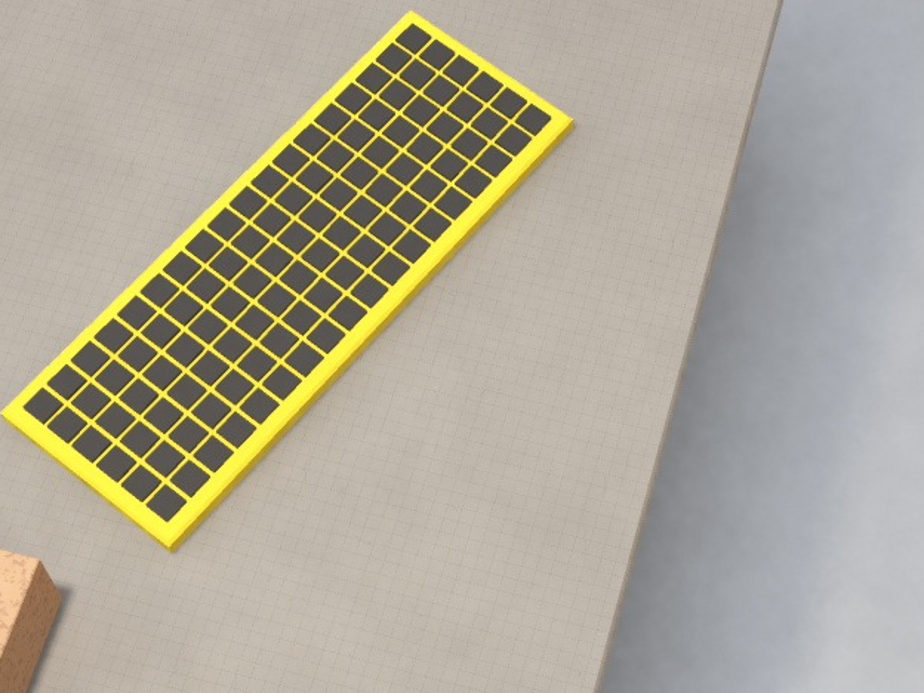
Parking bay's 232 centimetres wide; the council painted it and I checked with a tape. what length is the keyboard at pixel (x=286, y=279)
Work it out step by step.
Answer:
Distance ≈ 121.9 cm
Edges: (84, 484), (484, 60)
Apparent span = √((484 - 84)² + (484 - 60)²) = 583 px
Focal length ≈ 2080 px
Actual span = distance · apparent span / focal length = 121.9 · 583 / 2080 = 34.2 cm
